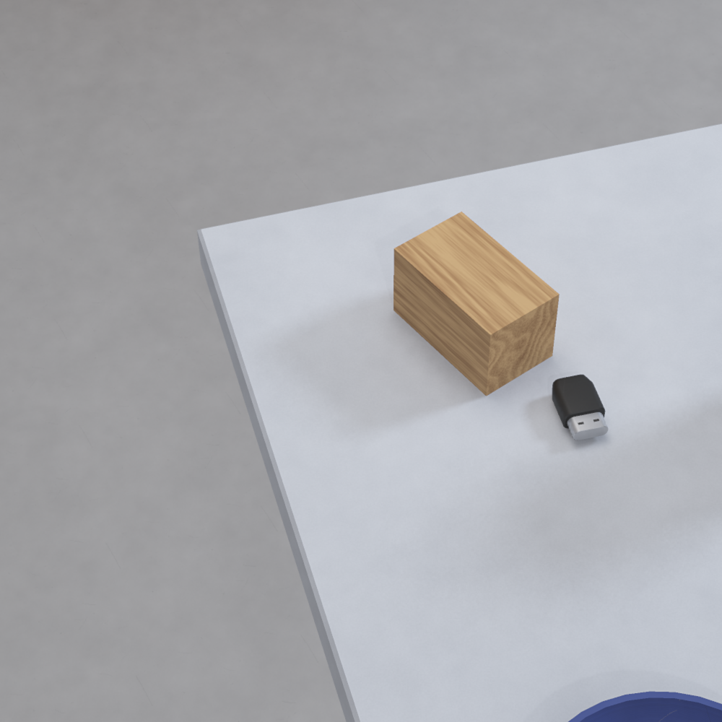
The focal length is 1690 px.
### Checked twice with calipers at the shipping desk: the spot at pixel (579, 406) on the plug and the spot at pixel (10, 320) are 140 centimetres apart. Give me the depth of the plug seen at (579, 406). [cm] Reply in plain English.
The depth is 83.6 centimetres.

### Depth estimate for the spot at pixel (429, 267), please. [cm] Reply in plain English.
That's 85.4 centimetres.

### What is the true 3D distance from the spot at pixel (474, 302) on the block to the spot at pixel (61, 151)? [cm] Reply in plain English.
Straight line: 159.1 centimetres.

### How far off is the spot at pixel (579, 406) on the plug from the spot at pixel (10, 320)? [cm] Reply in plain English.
It comes to 140 centimetres.

